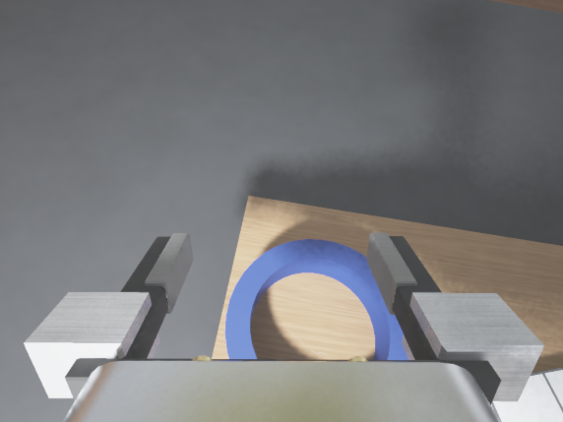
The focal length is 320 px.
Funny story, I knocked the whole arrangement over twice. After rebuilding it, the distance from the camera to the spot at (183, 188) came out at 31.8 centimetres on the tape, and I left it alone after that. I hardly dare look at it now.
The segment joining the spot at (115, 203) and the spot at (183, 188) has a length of 6.4 centimetres.
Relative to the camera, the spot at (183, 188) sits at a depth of 31.8 centimetres.
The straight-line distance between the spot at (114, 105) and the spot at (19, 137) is 10 centimetres.
